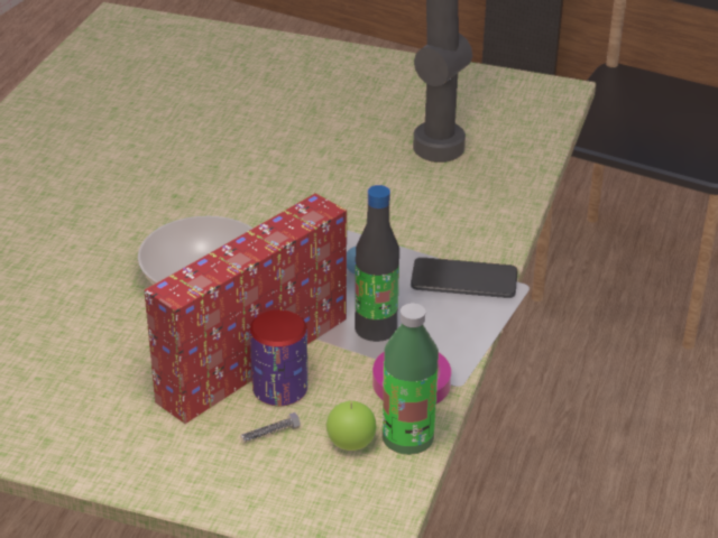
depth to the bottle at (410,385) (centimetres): 179
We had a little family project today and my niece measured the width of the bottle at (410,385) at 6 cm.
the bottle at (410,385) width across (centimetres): 6
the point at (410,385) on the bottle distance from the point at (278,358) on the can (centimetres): 17
